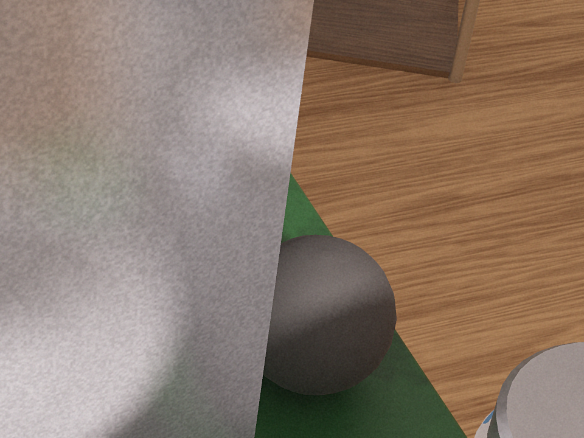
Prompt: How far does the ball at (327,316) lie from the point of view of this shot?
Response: 414 millimeters

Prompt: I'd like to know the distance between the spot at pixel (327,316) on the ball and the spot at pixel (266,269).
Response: 108 millimeters

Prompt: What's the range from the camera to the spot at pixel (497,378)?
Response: 1487 millimeters

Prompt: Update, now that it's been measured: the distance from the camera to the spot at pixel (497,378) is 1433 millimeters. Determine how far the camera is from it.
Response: 1433 millimeters

